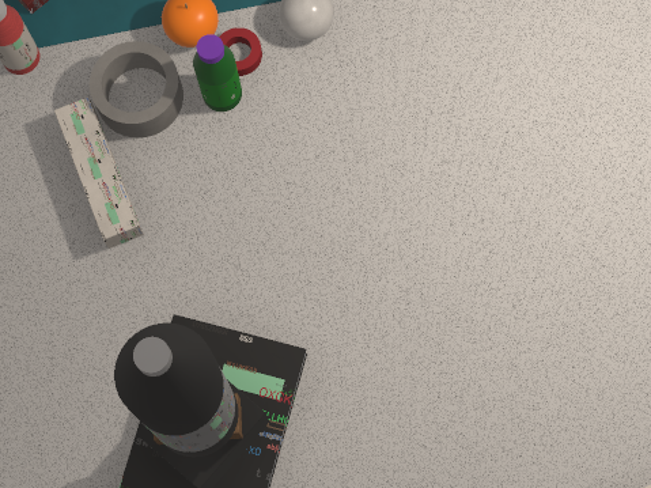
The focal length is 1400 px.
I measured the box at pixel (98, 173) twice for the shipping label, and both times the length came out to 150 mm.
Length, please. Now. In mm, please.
150 mm.

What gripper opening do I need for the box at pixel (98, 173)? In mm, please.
37 mm

